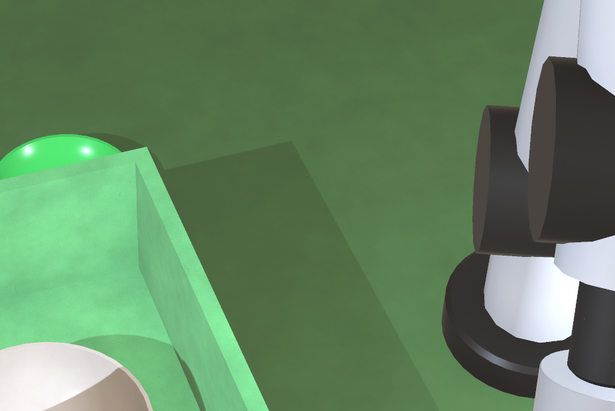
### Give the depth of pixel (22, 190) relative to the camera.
The camera sees pixel (22, 190) at a depth of 1.27 m.

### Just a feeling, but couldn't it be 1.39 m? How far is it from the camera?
The scene depth at pixel (22, 190) is 1.27 m.

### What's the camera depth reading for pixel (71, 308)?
The distance from the camera to pixel (71, 308) is 1.34 m.

